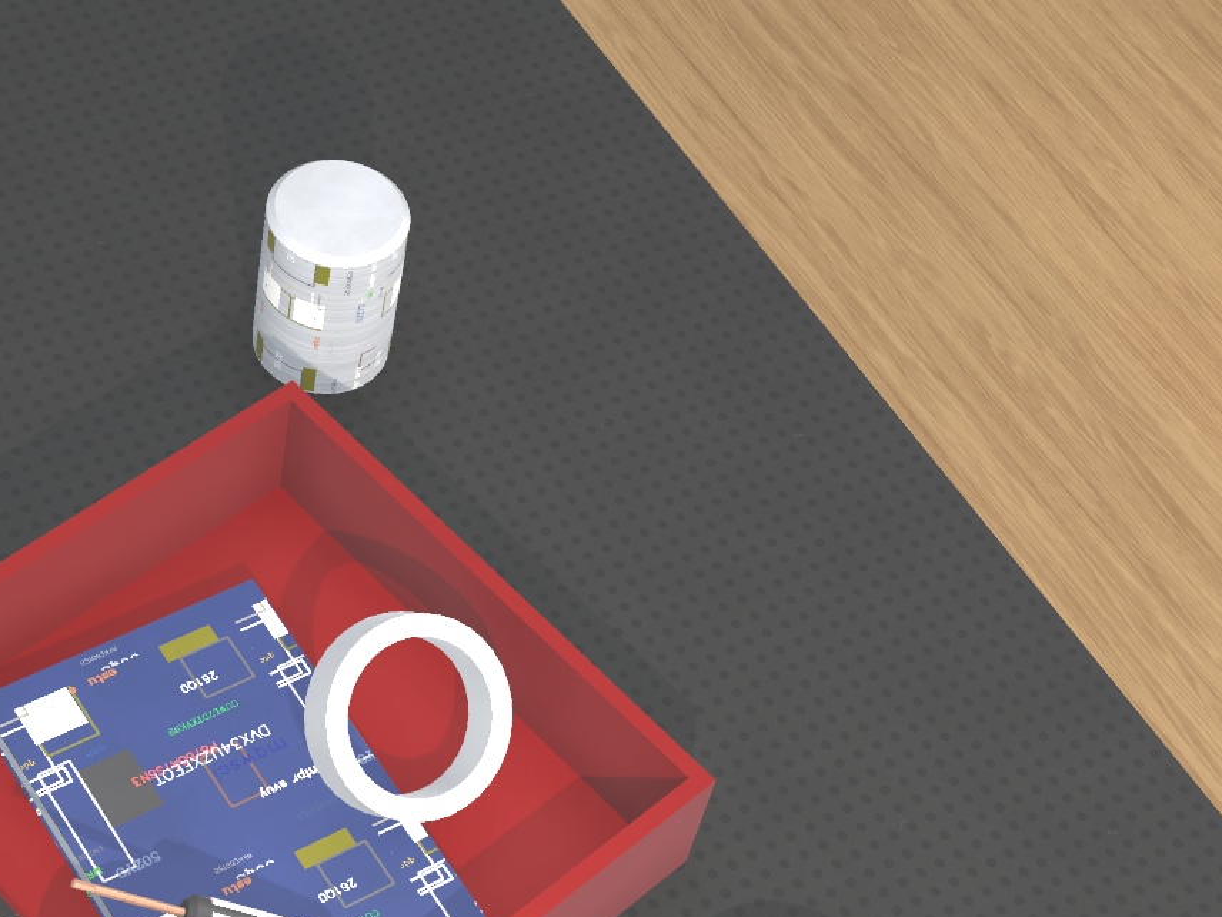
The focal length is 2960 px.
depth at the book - 1.4 metres.
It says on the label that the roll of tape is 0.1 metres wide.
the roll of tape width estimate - 0.1 metres.
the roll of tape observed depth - 1.4 metres.
